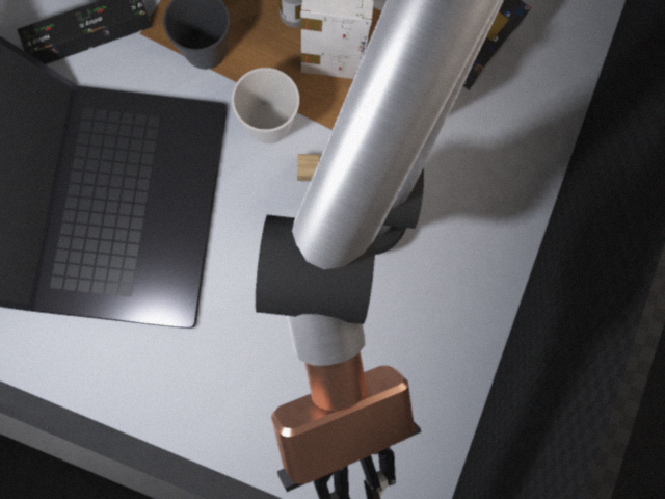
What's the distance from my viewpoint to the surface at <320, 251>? The camera is 447mm from the surface at <320, 251>.
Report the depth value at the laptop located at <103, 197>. Approximately 887mm.
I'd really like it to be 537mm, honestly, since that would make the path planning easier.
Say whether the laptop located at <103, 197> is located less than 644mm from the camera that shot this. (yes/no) No
